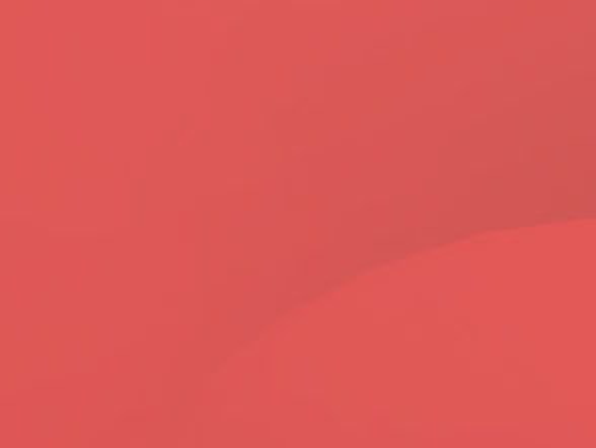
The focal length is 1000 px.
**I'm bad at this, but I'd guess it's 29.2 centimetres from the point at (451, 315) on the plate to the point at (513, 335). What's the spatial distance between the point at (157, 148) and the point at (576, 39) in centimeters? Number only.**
4.8

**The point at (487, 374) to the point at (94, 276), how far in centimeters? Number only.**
4.8

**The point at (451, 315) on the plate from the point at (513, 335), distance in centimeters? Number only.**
0.8

